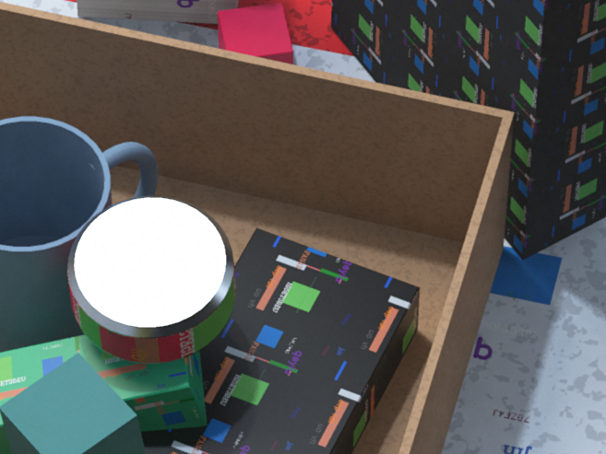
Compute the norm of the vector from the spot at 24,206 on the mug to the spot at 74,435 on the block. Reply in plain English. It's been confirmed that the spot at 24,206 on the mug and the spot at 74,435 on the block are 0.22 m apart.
The Euclidean distance from the spot at 24,206 on the mug to the spot at 74,435 on the block measures 0.22 m.
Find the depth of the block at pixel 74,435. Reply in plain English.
The distance between the lens and the block at pixel 74,435 is 1.78 m.
